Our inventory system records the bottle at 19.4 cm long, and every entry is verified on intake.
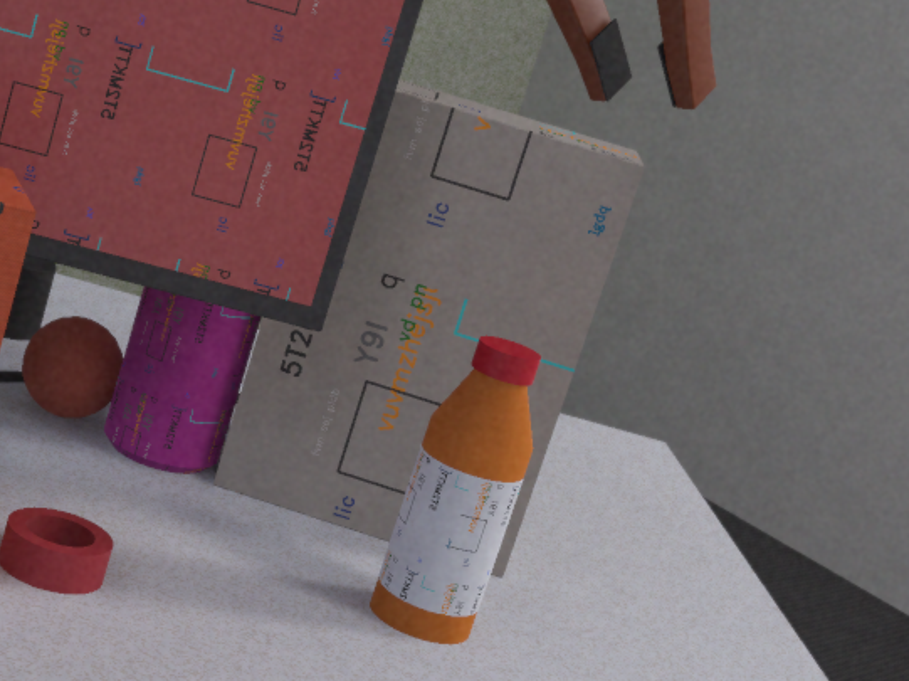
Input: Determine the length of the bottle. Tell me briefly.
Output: 19.4 cm.
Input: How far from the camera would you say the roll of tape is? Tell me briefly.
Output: It's 108.1 cm away.
